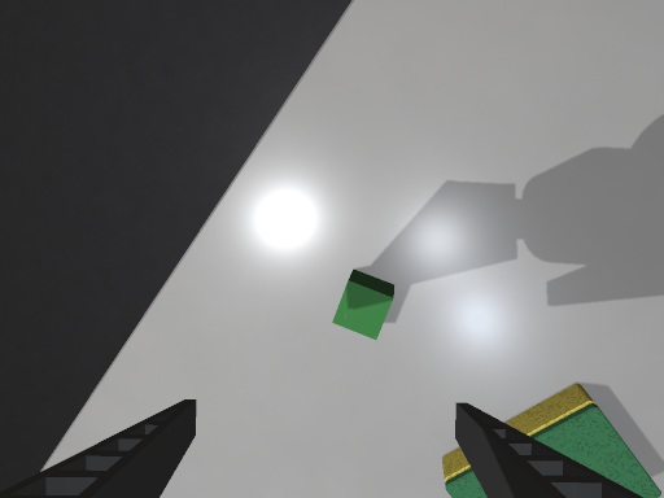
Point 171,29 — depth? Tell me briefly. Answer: Close to 1.161 m.
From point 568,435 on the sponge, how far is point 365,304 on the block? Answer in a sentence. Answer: That's roughly 0.149 m.
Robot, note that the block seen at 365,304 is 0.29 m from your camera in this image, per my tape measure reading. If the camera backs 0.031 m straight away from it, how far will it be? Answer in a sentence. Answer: It works out to 0.321 m.
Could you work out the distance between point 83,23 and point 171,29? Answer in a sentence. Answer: It comes to 0.27 m.
